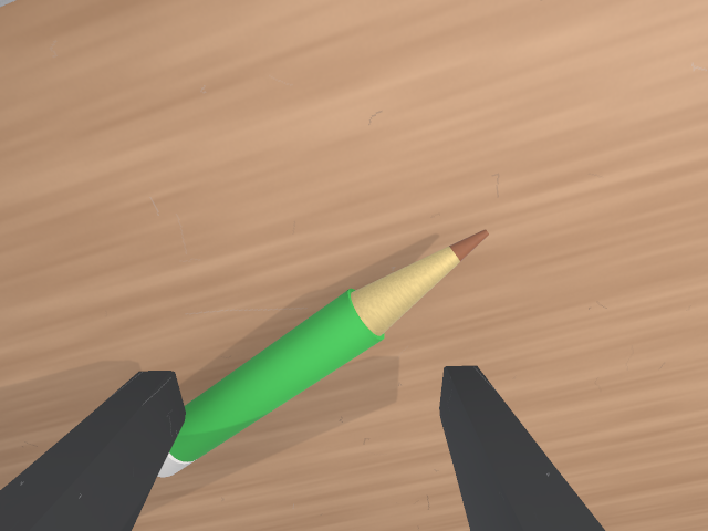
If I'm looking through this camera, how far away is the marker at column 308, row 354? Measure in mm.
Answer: 71
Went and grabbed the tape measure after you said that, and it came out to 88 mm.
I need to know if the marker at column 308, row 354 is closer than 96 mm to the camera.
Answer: yep
